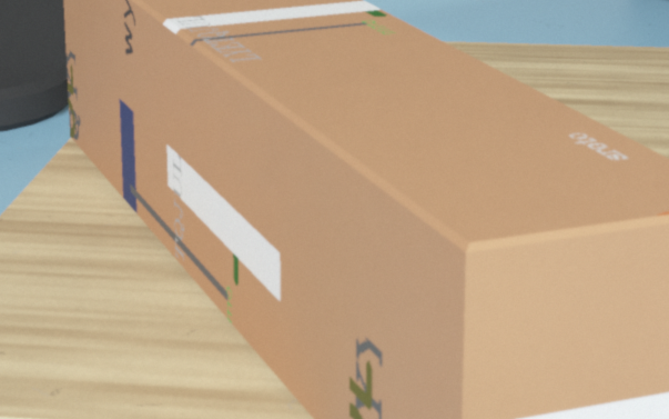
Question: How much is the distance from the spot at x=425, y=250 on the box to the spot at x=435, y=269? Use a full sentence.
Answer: From the spot at x=425, y=250 on the box to the spot at x=435, y=269 it is 0.003 m.

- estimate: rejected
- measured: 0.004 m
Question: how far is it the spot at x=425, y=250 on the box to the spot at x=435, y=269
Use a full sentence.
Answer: From the spot at x=425, y=250 on the box to the spot at x=435, y=269 it is 0.004 m.

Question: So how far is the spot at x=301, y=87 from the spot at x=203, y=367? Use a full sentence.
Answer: The vector from the spot at x=301, y=87 to the spot at x=203, y=367 has a length of 0.06 m.

